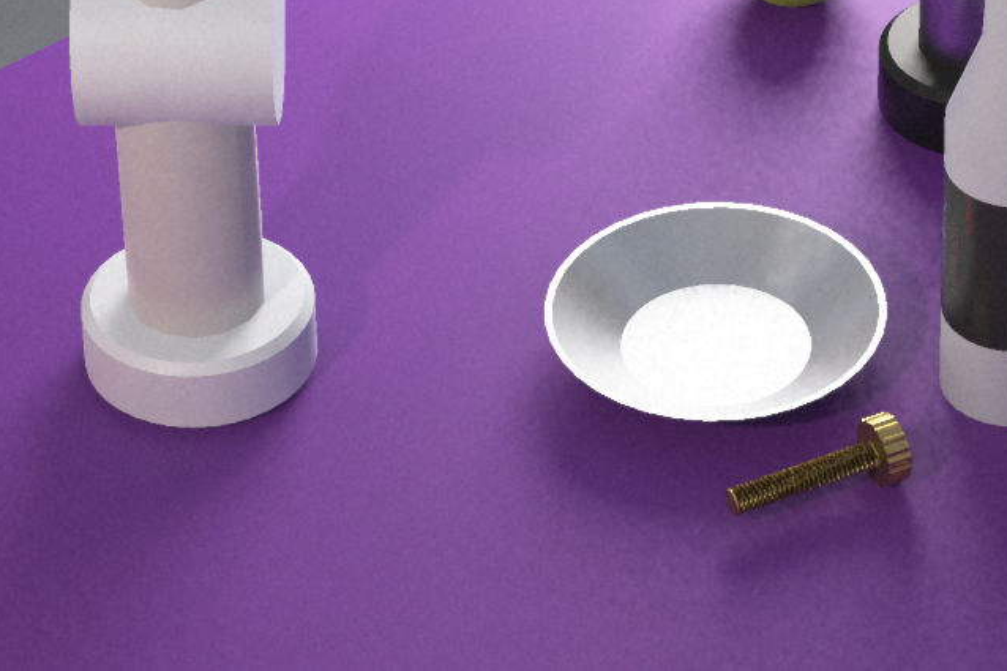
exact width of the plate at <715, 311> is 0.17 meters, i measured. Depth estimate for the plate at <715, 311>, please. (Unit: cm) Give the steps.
True size = 17.0 cm (from the question)
Endpoints: (545, 311), (886, 311)
Size in pixels = 886 − 545 = 341 px
Focal length ≈ 6300 px
Depth = focal length × true size ÷ size in pixels = 6300 × 17.0 ÷ 341 = 314.1 cm
